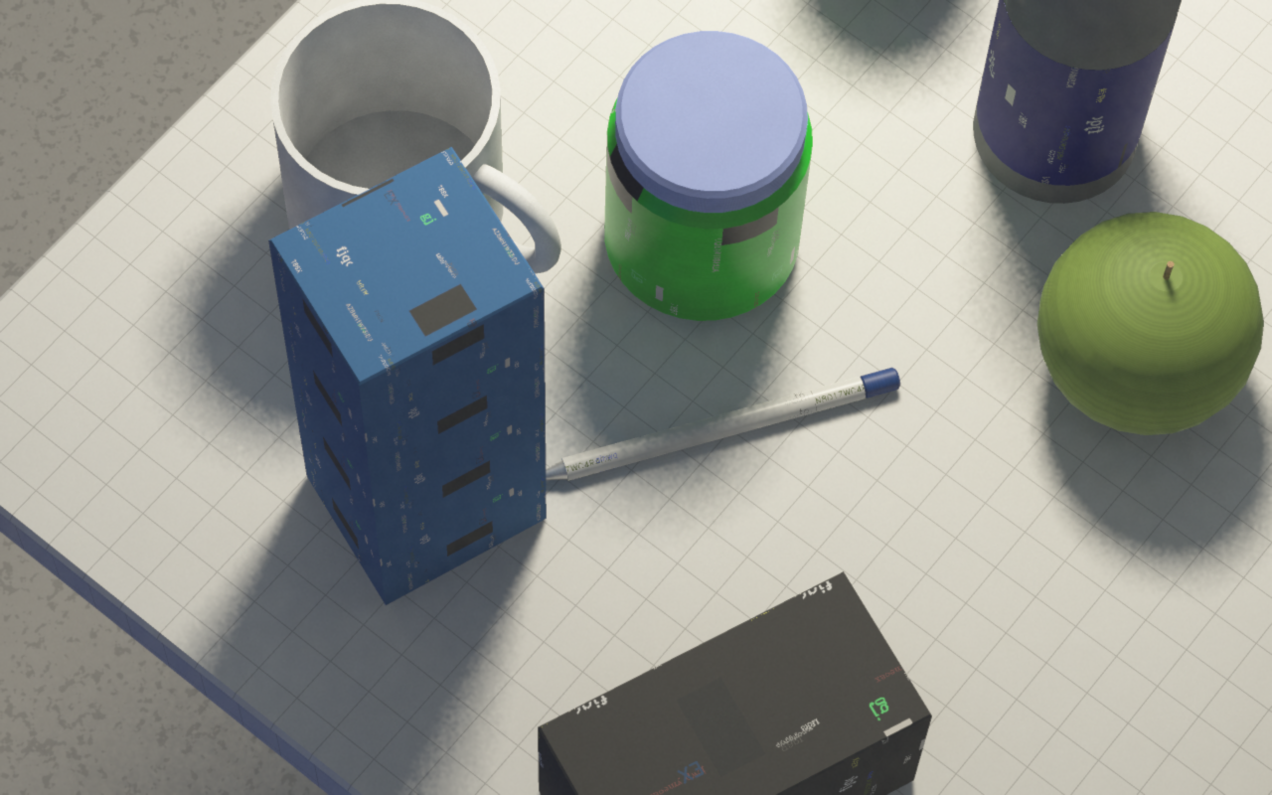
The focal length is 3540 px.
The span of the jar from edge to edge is 75 millimetres.
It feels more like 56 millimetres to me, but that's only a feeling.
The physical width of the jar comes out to 75 millimetres.
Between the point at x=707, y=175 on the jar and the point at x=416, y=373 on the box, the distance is 173 millimetres.
